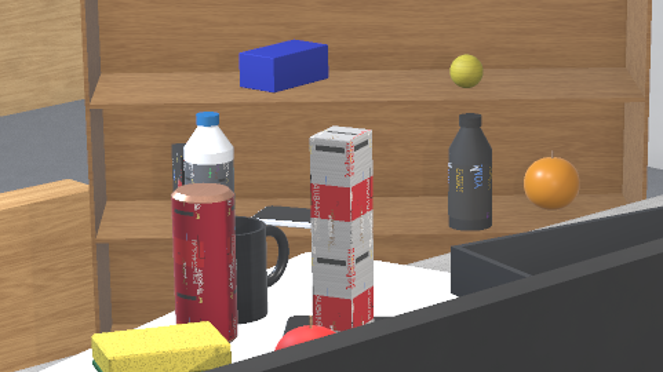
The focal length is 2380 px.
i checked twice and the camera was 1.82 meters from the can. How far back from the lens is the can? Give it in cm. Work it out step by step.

Depth = 182.0 cm, as given
No estimate is needed, so the answer is 182.0 cm.
